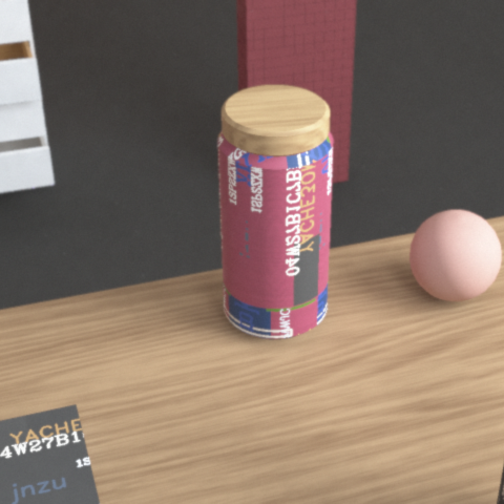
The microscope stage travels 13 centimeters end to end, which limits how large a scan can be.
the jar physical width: 6 centimeters
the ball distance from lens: 61 centimeters
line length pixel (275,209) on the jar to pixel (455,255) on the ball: 12 centimeters
